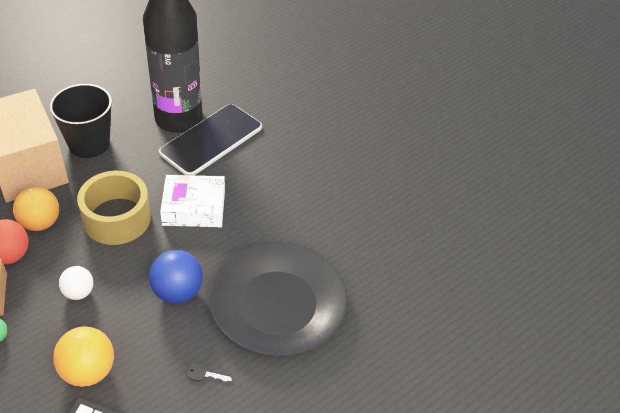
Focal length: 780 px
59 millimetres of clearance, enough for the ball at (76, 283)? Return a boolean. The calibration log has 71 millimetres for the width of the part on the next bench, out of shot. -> true
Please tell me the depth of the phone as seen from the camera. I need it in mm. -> It's about 1195 millimetres away.
